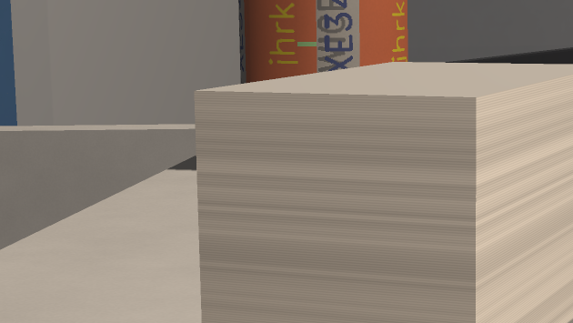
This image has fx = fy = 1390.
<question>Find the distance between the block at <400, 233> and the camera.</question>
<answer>8.1 in.</answer>
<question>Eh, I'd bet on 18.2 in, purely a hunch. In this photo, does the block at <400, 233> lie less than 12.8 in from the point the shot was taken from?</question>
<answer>Yes.</answer>
